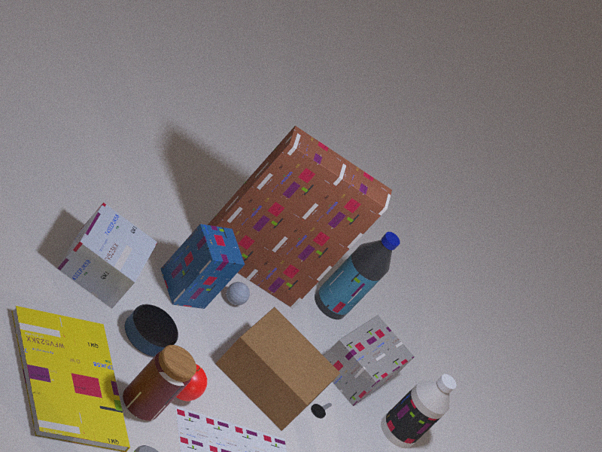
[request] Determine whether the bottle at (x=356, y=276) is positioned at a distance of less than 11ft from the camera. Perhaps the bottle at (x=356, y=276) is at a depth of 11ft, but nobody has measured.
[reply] no
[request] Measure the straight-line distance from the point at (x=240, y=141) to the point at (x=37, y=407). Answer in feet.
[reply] About 3ft apart.
